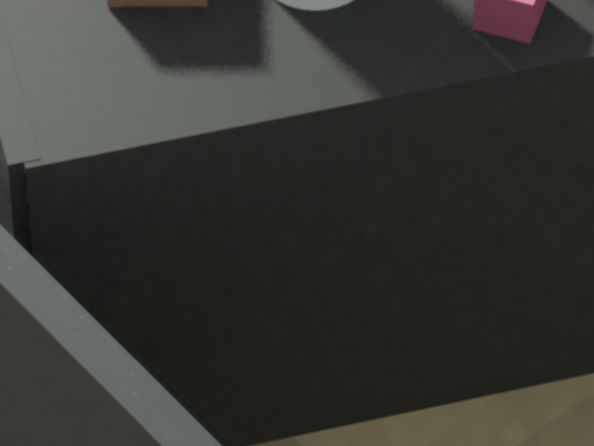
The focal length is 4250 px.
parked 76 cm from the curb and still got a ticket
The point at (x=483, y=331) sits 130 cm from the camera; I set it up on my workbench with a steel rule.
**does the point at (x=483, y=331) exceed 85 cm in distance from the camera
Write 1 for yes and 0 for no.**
1

